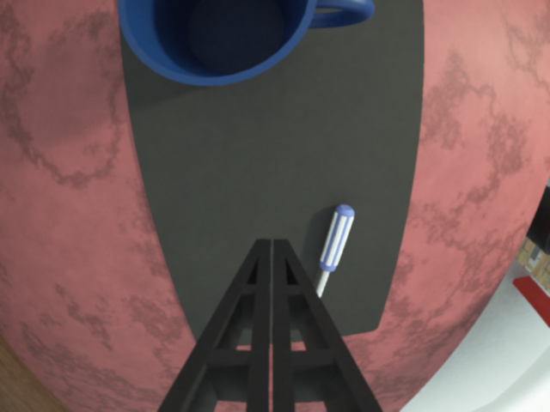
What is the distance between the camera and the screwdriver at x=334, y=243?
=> 9.2 inches
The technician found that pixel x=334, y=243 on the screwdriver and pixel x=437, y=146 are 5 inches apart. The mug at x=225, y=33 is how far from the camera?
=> 6.5 inches
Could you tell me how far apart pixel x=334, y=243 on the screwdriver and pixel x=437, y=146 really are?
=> 5 inches
